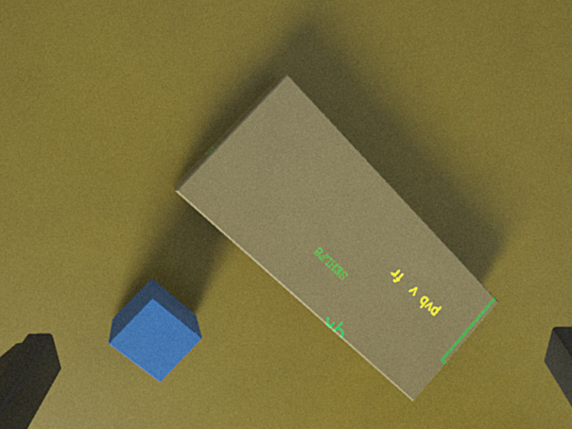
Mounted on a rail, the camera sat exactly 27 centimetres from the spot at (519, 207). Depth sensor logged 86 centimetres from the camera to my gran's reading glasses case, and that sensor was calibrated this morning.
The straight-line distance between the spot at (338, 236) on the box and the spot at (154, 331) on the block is 8 centimetres.
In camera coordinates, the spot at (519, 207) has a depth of 27 centimetres.
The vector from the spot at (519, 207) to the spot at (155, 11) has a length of 20 centimetres.
